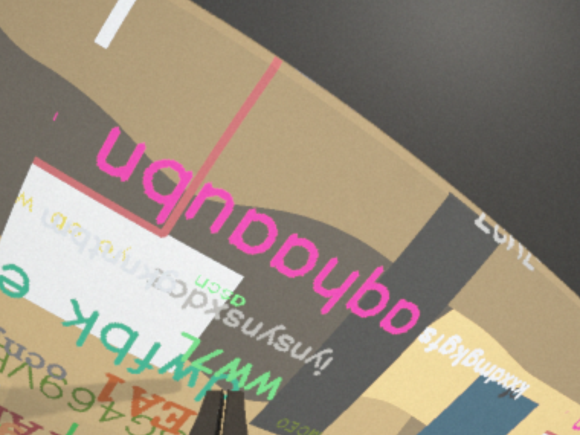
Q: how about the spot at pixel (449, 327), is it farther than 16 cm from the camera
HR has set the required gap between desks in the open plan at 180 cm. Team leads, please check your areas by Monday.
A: No
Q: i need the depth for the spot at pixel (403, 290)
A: Approx. 12.1 cm
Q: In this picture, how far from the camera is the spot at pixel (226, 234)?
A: Approx. 10.8 cm
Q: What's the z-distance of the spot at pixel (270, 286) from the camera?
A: Approx. 11.5 cm
